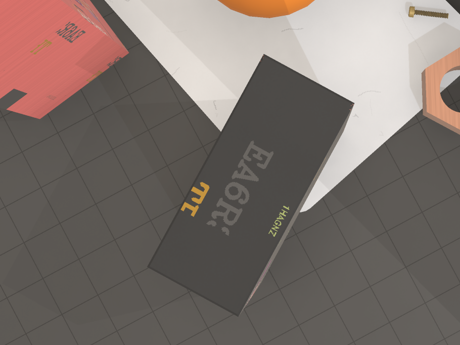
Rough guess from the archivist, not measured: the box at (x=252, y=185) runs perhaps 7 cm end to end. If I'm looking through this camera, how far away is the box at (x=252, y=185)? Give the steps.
Real span ≈ 9.0 cm
Opposite edges: (194, 292), (311, 79)
Apparent span = √((311 − 194)² + (292 − 79)²) = 243 px
Focal length ≈ 1080 px
Distance = focal length × real span / apparent span = 1080 × 9.0 / 243 = 40.0 cm
